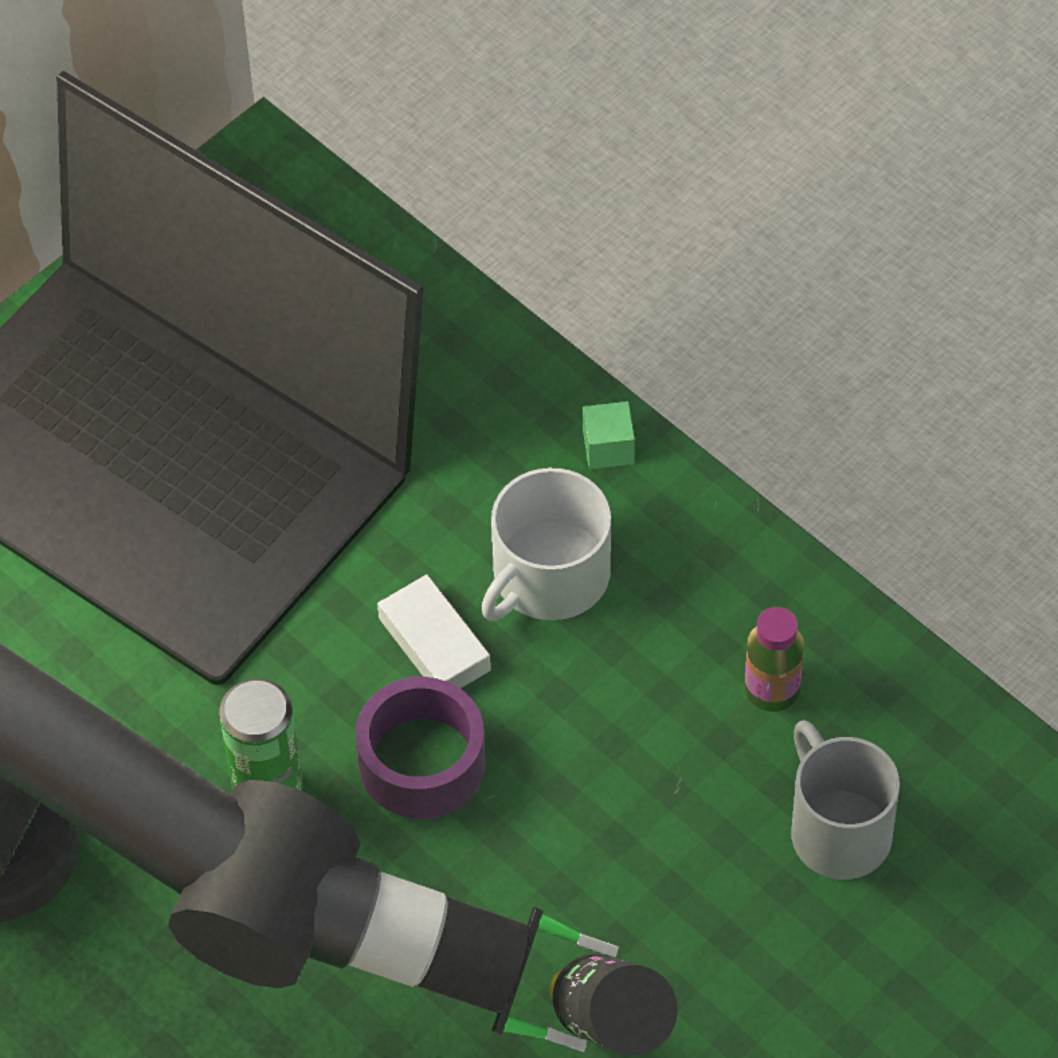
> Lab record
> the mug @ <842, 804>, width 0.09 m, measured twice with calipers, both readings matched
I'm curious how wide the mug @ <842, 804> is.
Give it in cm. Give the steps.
Physical span = 9.0 cm (your figure)
There's nothing to calculate: the width is 9.0 cm.
